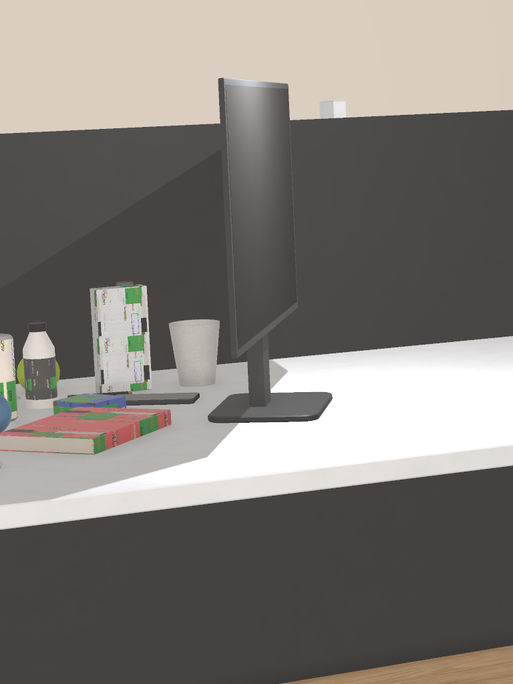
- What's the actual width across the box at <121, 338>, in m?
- 0.1 m
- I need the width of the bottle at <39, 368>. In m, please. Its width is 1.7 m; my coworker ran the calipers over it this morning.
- About 0.05 m, going by the photo. Is 1.7 m a typo?
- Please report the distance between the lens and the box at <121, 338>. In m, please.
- 2.93 m
